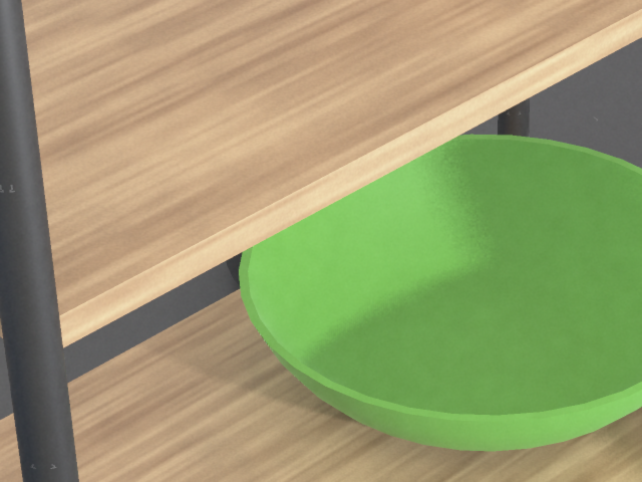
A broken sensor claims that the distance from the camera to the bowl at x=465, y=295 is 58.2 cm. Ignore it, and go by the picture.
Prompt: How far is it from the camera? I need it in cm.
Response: 79 cm

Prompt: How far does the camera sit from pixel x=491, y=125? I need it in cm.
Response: 126.2 cm

